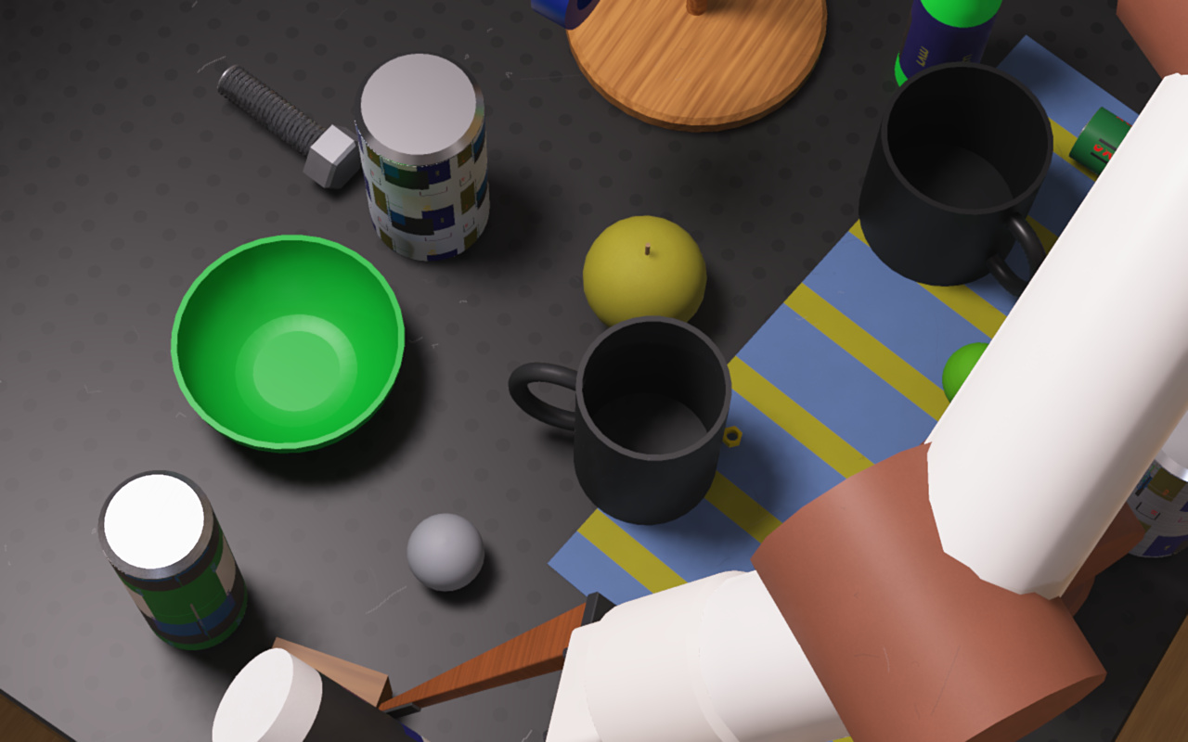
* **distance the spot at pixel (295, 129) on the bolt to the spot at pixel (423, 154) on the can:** 143 millimetres
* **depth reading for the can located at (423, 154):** 1097 millimetres
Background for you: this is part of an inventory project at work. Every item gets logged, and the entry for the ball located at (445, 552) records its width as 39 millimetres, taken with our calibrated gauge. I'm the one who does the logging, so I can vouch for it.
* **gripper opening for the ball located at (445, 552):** 39 millimetres
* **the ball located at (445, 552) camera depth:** 1108 millimetres
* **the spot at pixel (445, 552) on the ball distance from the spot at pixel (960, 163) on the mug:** 373 millimetres
